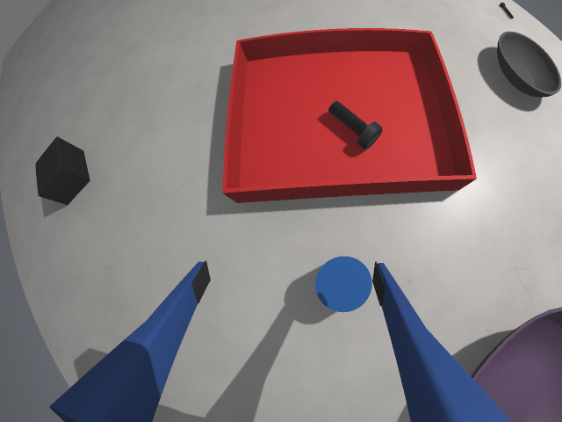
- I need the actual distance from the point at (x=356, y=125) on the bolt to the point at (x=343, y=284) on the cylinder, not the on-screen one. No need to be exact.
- 5 in
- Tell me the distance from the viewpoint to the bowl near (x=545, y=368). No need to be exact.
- 5 in
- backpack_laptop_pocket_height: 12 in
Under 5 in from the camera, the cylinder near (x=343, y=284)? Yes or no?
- no
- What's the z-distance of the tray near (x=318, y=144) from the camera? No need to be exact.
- 8 in
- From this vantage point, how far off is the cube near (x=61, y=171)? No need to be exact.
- 9 in
